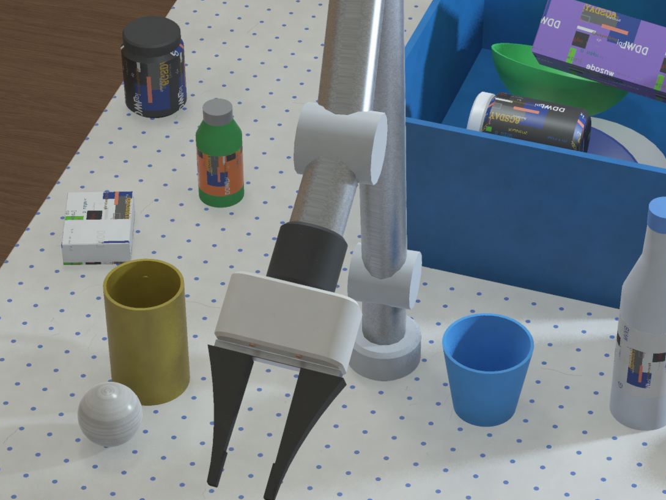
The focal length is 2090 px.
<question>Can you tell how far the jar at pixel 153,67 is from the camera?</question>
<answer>I'd say 222 centimeters.</answer>
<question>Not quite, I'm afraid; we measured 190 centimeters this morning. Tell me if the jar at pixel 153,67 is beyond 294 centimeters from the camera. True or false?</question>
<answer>False.</answer>
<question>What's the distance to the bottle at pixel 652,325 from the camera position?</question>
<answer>155 centimeters from the camera.</answer>
